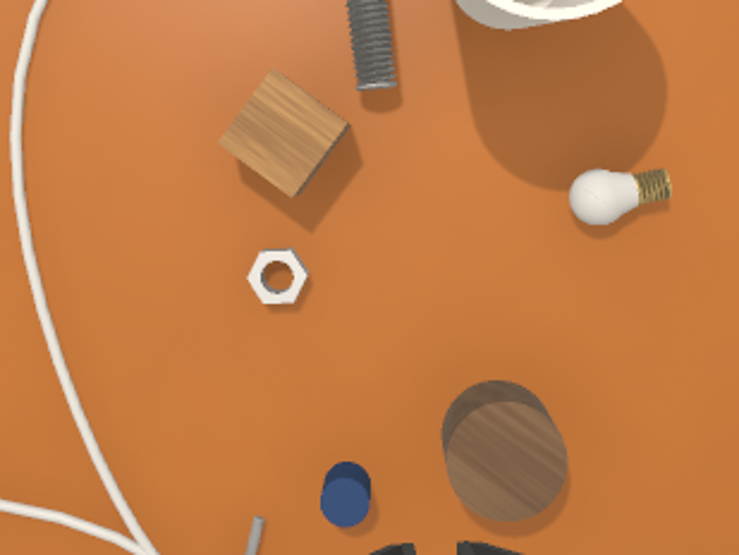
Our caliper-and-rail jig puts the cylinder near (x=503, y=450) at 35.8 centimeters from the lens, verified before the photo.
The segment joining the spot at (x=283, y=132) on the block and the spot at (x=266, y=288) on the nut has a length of 6.3 centimeters.
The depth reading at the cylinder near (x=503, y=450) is 35.8 centimeters.
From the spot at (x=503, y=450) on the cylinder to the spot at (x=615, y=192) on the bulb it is 9.8 centimeters.
